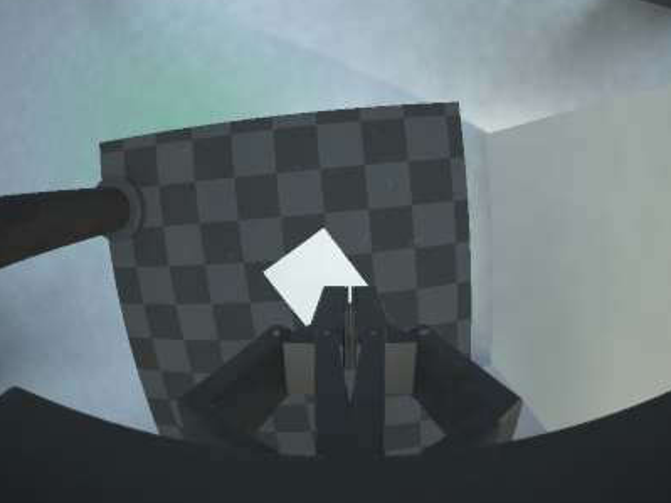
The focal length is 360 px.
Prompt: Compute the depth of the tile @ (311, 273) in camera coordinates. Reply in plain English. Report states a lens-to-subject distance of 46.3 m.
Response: That 46.3 m doesn't fit this picture. I'd estimate 46.3 cm.

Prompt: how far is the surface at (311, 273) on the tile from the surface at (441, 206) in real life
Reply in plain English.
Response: Estimated: 18.5 cm.

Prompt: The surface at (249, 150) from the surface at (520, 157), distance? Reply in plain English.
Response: Approximately 71.1 cm.

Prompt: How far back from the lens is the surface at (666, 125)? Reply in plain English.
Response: Roughly 33.8 cm.

